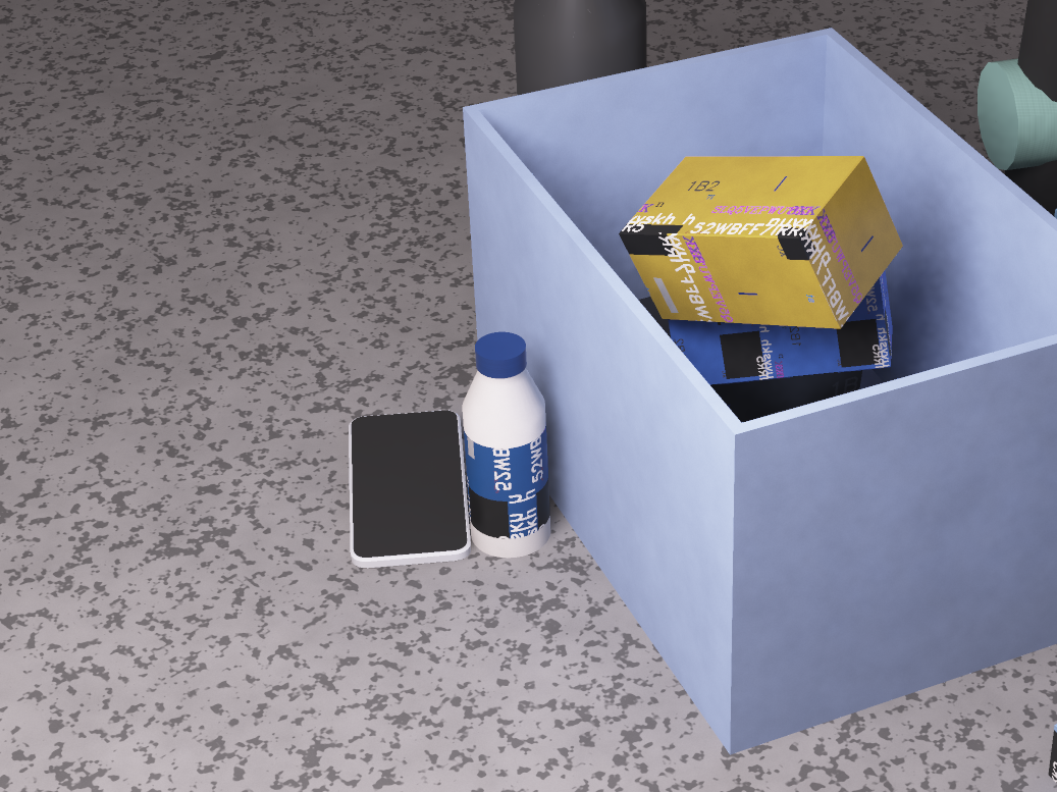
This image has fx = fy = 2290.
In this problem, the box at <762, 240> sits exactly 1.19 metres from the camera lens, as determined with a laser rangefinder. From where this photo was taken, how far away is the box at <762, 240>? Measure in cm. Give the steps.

Depth = 119.0 cm (as stated)
There's nothing to calculate: the depth is 119.0 cm.
